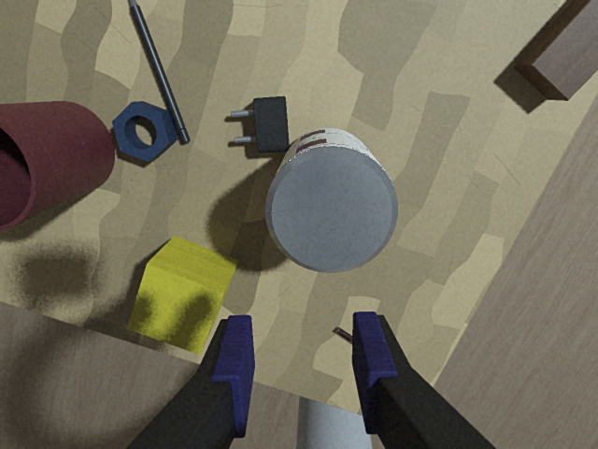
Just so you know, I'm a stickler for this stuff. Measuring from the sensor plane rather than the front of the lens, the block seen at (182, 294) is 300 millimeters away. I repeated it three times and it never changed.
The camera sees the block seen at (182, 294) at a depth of 300 millimeters.
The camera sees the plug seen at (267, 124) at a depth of 294 millimeters.
